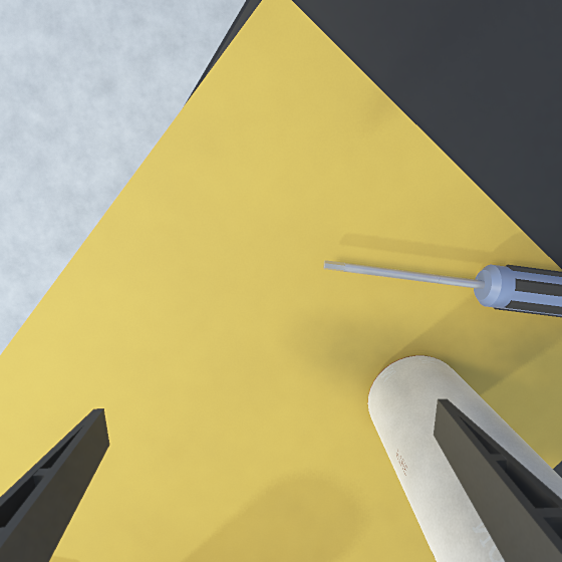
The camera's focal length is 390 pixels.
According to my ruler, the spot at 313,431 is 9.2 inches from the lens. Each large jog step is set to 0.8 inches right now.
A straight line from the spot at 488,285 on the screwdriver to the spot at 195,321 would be 6.1 inches long.
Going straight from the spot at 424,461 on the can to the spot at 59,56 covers 50 inches.
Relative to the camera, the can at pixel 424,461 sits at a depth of 6.1 inches.
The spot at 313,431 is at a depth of 9.2 inches.
